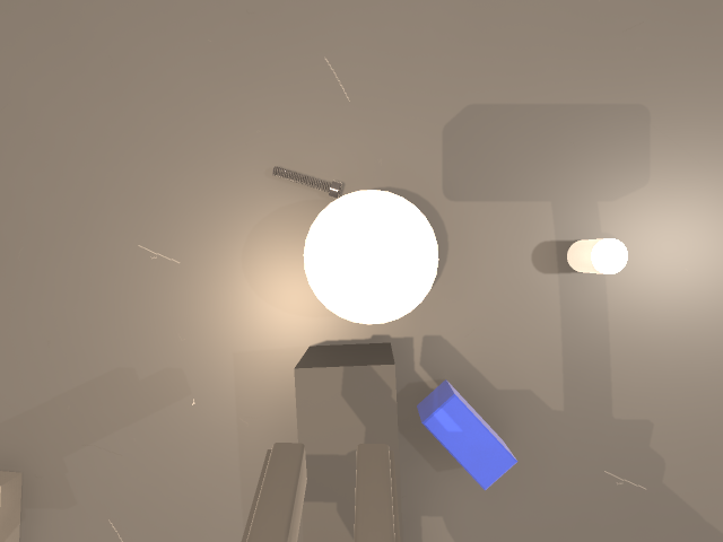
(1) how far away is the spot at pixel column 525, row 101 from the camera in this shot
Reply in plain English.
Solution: The z-distance from the camera to the spot at pixel column 525, row 101 is 24 centimeters.
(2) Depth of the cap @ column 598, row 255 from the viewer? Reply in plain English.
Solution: The cap @ column 598, row 255 is at a depth of 21.5 centimeters.
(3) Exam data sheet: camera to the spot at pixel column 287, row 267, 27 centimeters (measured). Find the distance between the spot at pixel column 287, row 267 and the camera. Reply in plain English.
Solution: Relative to the camera, the spot at pixel column 287, row 267 sits at a depth of 27 centimeters.
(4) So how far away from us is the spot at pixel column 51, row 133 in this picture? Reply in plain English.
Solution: The spot at pixel column 51, row 133 sits 27.1 centimeters from the camera.
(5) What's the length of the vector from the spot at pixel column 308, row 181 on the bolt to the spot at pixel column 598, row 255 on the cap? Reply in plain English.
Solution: A straight line from the spot at pixel column 308, row 181 on the bolt to the spot at pixel column 598, row 255 on the cap would be 17.3 centimeters long.
